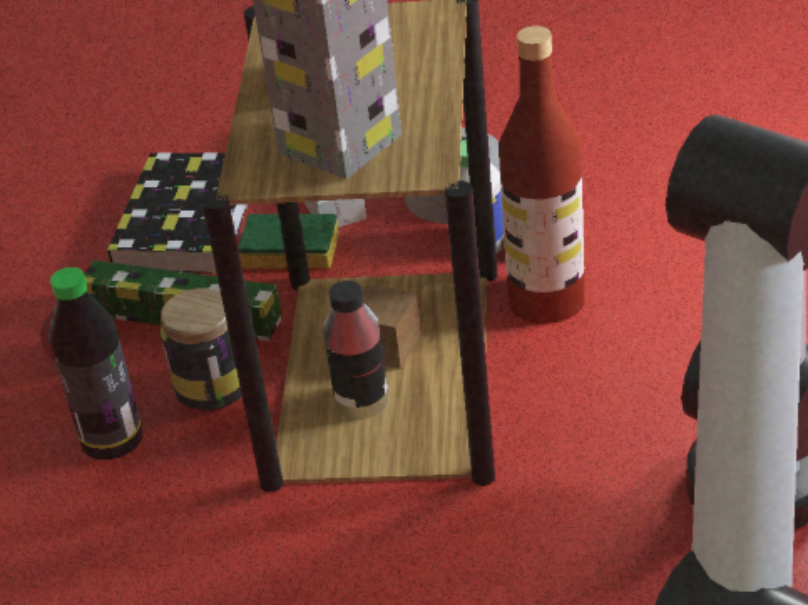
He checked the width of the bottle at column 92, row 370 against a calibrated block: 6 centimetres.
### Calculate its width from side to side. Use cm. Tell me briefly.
6 centimetres

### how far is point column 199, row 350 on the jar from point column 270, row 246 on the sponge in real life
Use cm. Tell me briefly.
Straight line: 24 centimetres.

